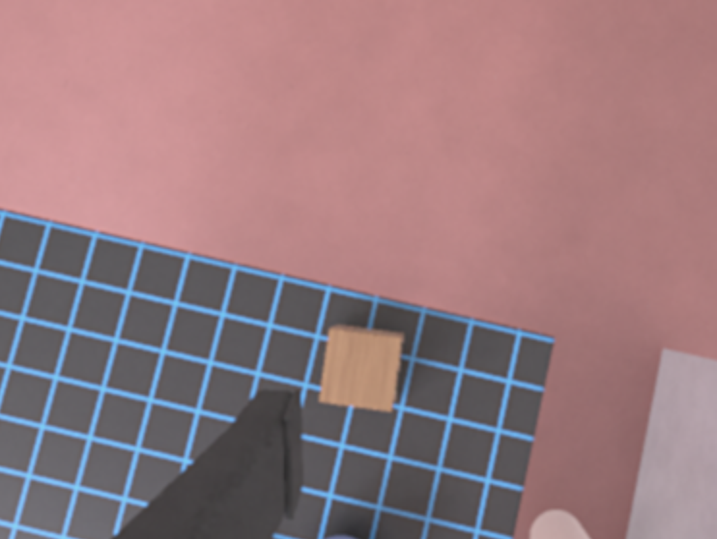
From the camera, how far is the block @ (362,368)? 456 mm
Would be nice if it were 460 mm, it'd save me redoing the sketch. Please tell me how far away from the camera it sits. 456 mm
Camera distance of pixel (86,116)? 1293 mm
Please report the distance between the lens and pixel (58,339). 524 mm
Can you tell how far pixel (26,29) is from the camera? 1309 mm
